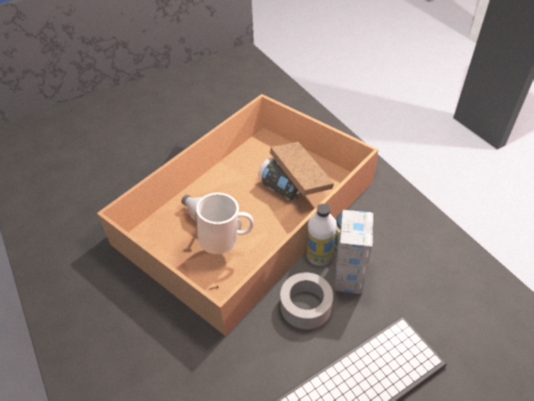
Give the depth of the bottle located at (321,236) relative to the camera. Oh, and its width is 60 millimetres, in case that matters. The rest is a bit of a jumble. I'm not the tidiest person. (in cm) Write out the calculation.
Actual size ≈ 6.0 cm, as given
Endpoints: (308, 233), (335, 235)
Apparent size = √((335 - 308)² + (235 - 233)²) = 27 px
Focal length ≈ 490 px
Distance = focal length · actual size / apparent size = 490 · 6.0 / 27 = 108.9 cm
